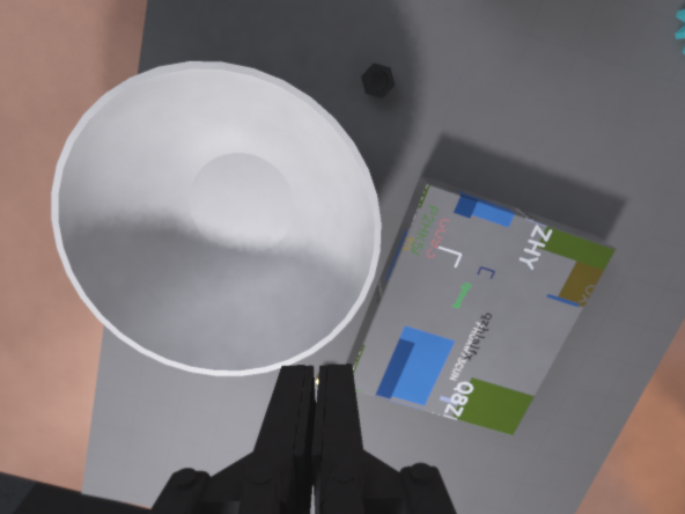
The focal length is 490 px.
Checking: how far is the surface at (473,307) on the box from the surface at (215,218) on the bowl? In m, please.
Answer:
0.16
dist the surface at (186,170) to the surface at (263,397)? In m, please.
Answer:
0.16
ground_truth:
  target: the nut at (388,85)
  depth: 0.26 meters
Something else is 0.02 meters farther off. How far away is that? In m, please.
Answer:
0.28
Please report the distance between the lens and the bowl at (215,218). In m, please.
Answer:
0.289
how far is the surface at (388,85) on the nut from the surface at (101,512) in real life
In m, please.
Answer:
0.645
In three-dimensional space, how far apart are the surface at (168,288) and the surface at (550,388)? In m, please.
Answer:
0.256
